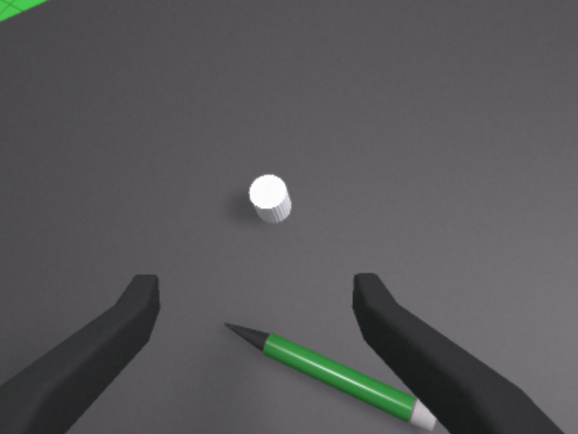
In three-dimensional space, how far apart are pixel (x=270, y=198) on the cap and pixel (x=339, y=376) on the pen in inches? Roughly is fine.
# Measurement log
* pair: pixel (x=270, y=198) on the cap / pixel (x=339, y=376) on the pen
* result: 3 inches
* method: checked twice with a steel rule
3 inches
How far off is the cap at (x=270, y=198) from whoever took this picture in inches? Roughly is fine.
Approximately 9 inches
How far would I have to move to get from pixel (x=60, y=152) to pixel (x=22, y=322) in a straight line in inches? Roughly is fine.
Approximately 4 inches
